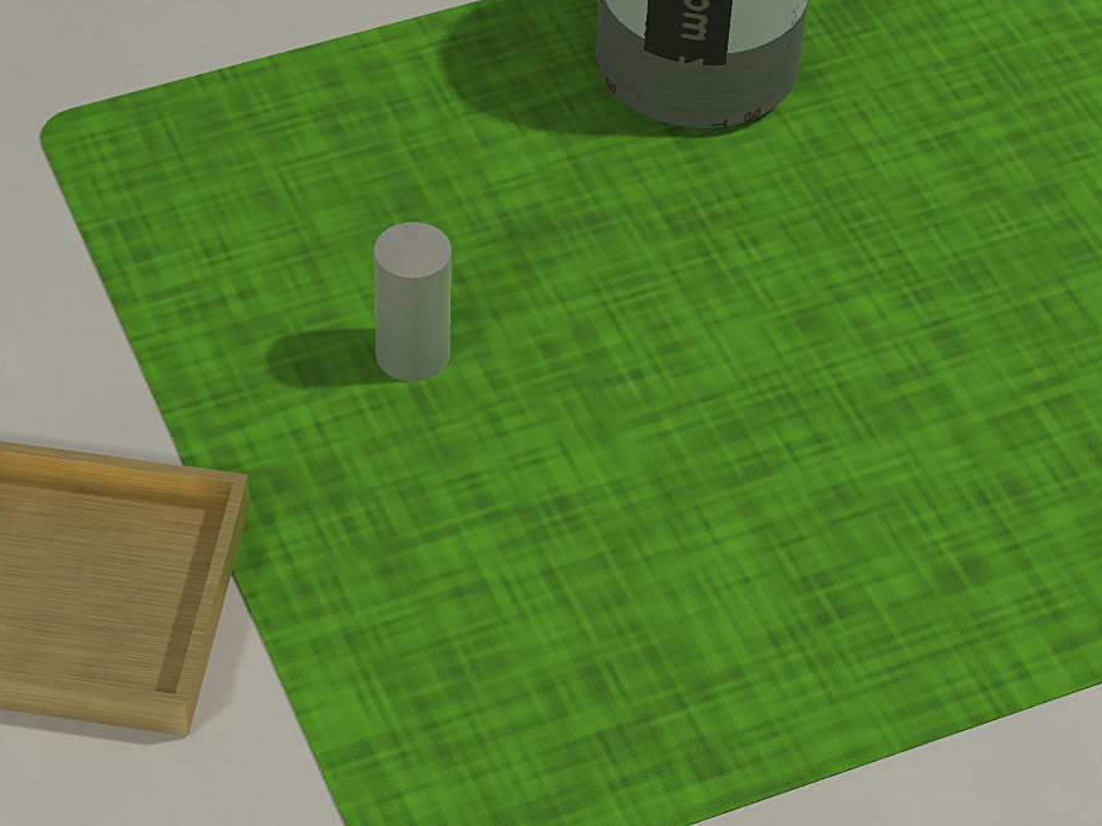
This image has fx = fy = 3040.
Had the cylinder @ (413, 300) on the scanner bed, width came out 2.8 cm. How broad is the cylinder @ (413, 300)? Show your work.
Actual span = 2.8 cm (given)
Answer: 2.8 cm
